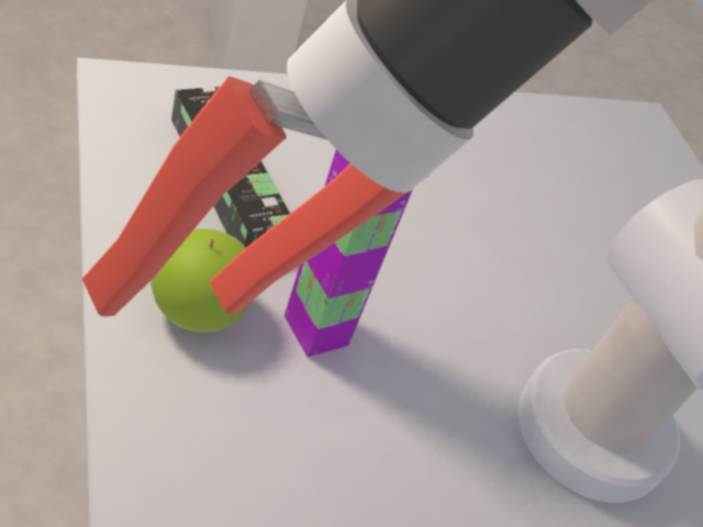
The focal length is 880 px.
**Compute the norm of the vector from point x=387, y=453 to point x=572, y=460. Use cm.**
14cm

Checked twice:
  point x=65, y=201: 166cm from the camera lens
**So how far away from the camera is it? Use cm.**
166cm

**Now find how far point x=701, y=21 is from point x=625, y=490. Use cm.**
257cm

